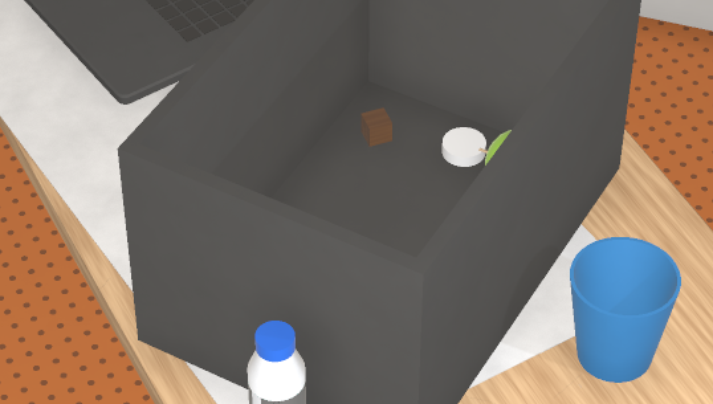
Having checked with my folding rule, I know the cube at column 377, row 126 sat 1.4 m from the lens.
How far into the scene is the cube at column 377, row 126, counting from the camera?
1.4 m

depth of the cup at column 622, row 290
1.28 m

